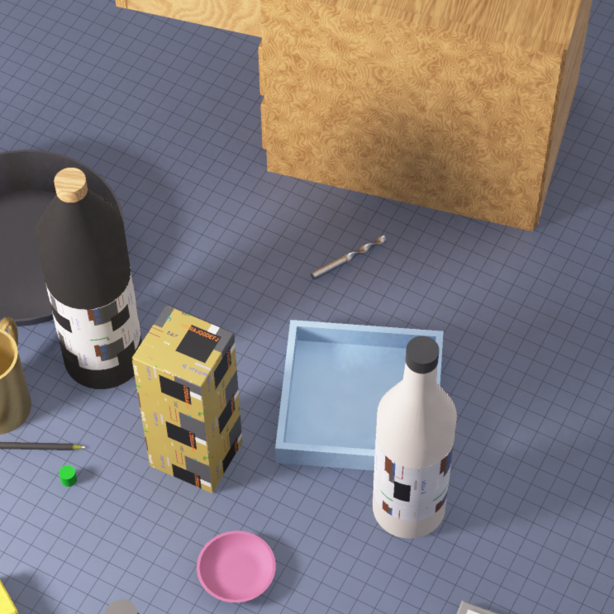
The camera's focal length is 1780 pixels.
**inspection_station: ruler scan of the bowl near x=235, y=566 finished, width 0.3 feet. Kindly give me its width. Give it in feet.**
0.3

